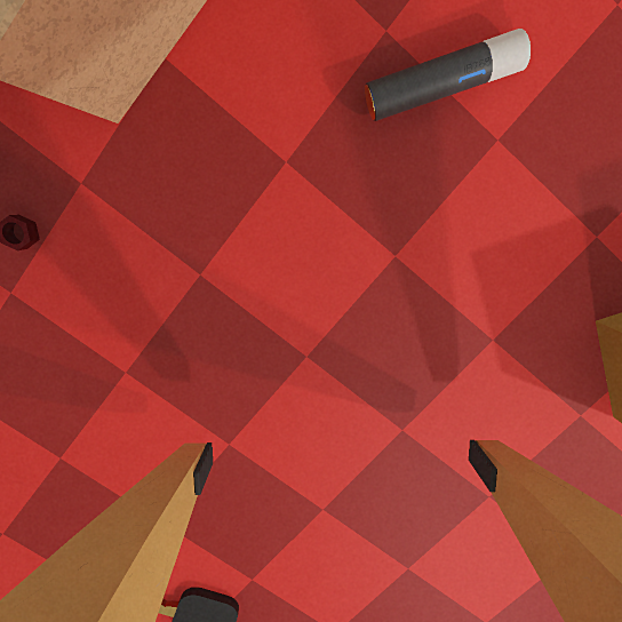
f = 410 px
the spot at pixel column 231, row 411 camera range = 0.151m.
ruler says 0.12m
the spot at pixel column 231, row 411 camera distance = 0.12m.
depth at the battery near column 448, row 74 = 0.088m.
